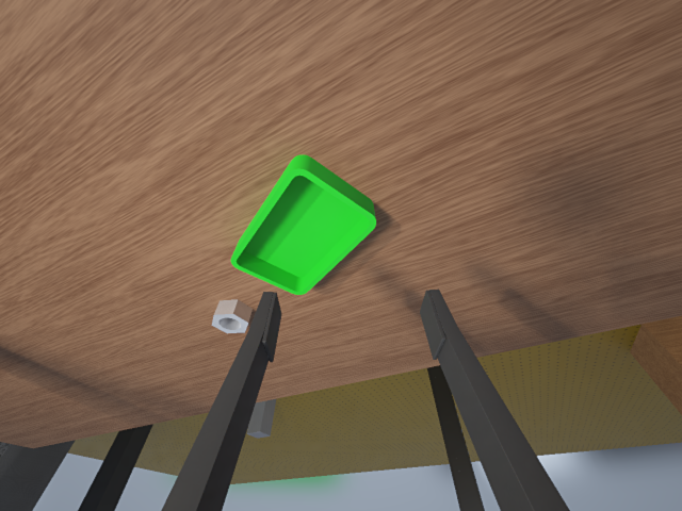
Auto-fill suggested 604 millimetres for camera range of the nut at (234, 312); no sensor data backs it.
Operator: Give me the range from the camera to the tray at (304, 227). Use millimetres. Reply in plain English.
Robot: 204 millimetres or so.
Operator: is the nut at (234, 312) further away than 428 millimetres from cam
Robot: Nope
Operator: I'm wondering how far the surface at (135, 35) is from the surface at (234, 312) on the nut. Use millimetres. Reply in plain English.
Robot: Roughly 202 millimetres in a straight line.
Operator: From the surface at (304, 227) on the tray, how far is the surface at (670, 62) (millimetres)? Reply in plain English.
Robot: Roughly 217 millimetres.
